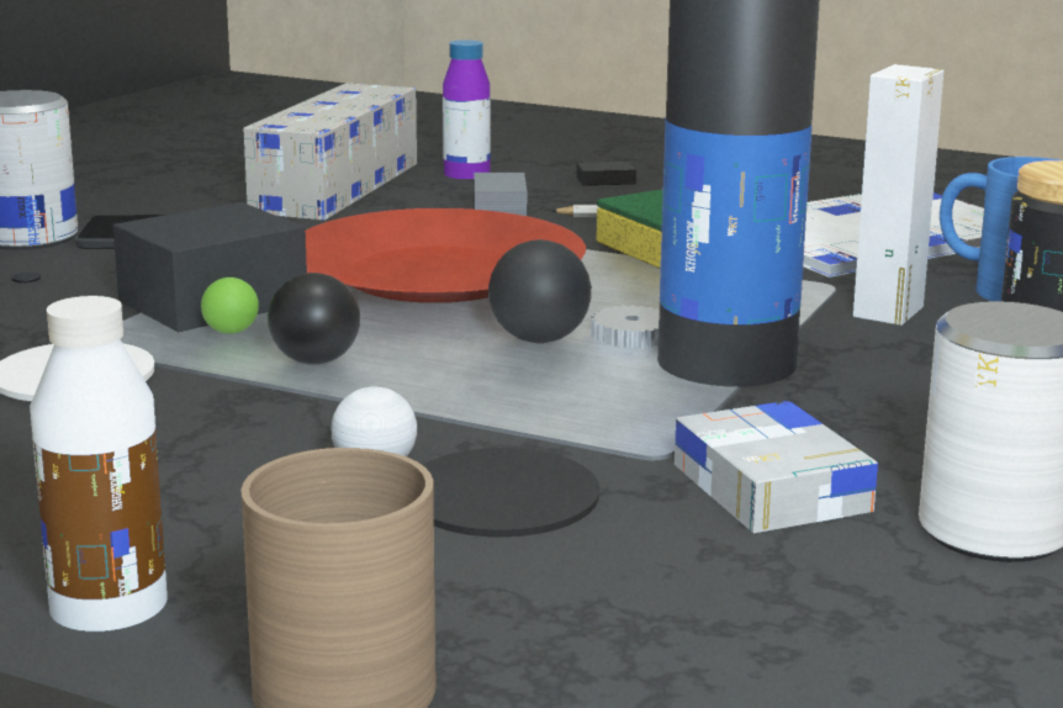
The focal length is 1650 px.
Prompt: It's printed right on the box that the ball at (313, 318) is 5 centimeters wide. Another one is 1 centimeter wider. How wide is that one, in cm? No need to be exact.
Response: 6

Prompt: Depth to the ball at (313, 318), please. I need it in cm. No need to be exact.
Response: 90

